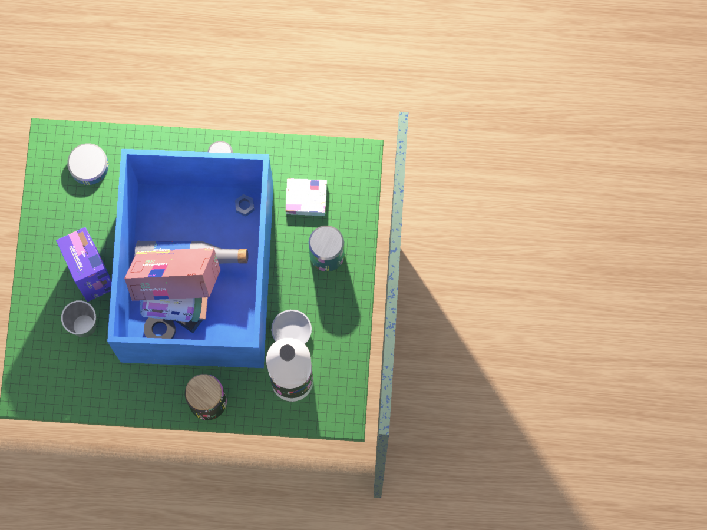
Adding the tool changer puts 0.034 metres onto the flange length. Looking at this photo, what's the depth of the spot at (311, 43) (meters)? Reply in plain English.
The spot at (311, 43) sits 5.07 metres from the camera.
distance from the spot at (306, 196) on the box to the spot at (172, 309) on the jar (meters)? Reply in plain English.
A string stretched from the spot at (306, 196) on the box to the spot at (172, 309) on the jar would measure 0.39 metres.
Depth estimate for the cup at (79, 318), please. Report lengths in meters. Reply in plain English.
The depth of the cup at (79, 318) is 3.95 metres.
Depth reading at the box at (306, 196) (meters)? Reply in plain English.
The camera sees the box at (306, 196) at a depth of 3.99 metres.
